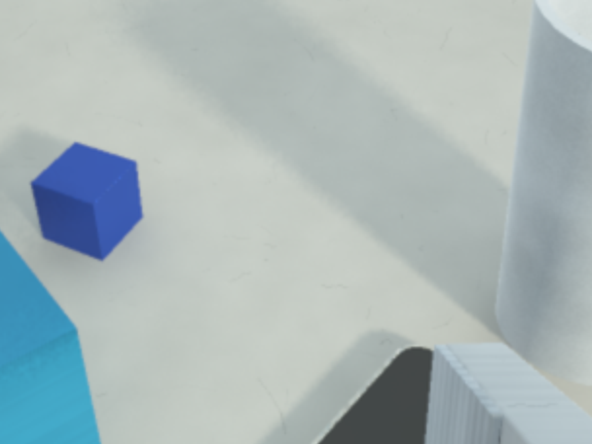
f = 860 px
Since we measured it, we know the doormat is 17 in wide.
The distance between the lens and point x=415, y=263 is 12 in.
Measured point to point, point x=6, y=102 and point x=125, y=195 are 4 in apart.
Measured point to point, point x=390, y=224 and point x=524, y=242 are 3 in apart.
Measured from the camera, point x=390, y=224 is 13 in away.
